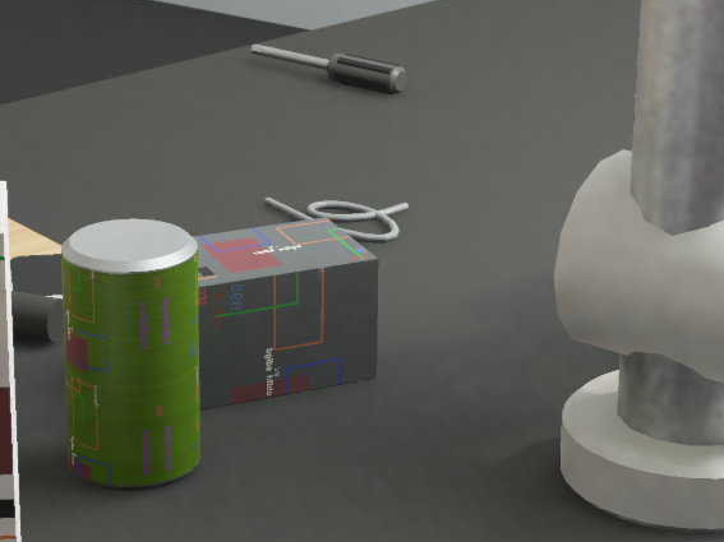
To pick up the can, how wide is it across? roughly 0.064m
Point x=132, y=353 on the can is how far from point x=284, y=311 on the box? roughly 0.139m
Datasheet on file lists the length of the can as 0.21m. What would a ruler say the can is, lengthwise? 0.21m
